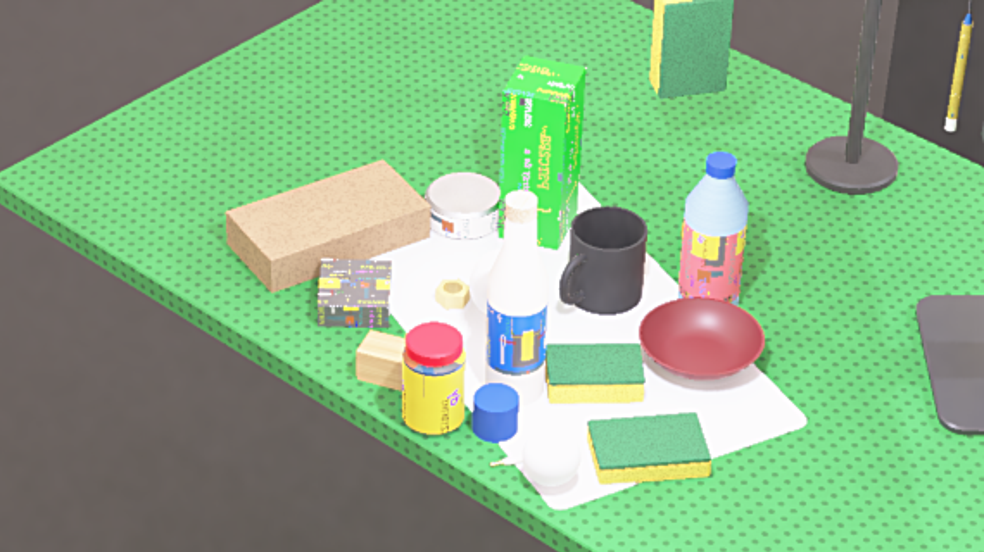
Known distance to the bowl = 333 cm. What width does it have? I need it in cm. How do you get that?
Distance from the camera ≈ 333.0 cm, as given
Edge pixels: (639, 338), (763, 338)
Apparent span = 763 − 639 = 124 px
Focal length ≈ 2650 px
True span = distance from the camera × apparent span / focal length = 333.0 × 124 / 2650 = 15.6 cm
